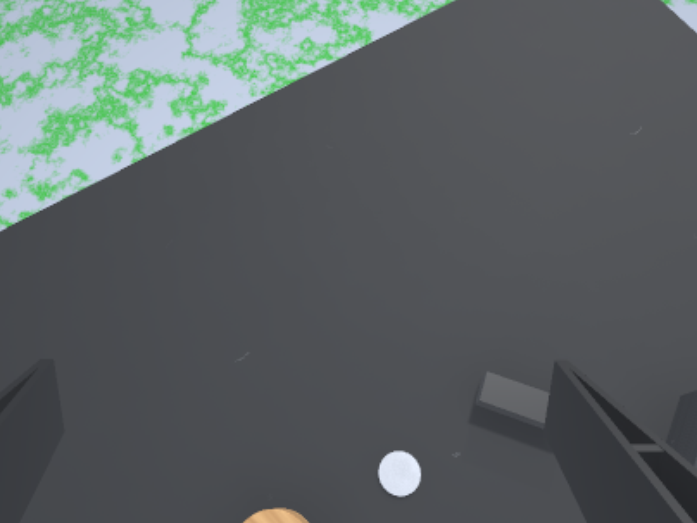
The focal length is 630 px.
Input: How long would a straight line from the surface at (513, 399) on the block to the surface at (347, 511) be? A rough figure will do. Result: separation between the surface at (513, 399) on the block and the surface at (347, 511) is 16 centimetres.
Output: 16 centimetres
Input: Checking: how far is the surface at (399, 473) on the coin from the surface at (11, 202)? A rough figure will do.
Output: approx. 185 centimetres
